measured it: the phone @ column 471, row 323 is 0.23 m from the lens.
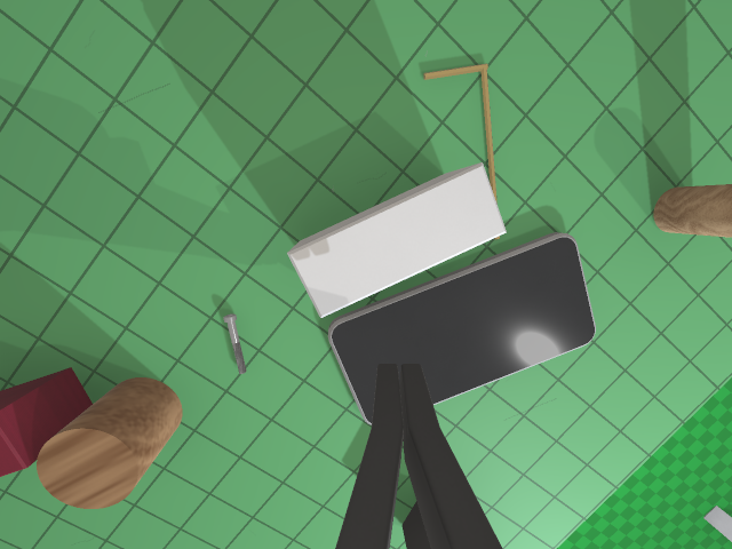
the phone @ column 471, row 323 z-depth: 0.23 m.
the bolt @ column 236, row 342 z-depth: 0.223 m.
